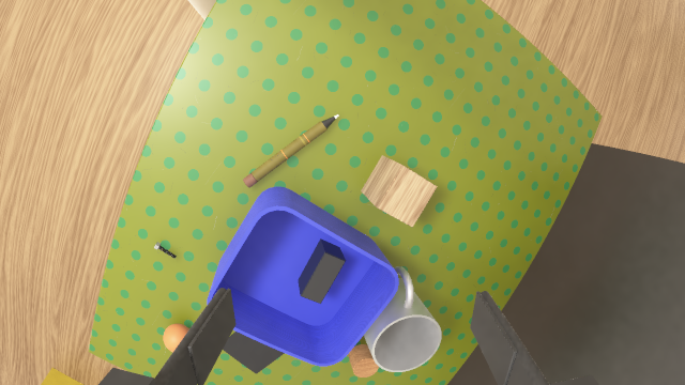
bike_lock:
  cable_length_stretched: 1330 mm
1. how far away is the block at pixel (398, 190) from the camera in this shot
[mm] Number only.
376
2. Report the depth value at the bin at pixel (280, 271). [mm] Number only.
453
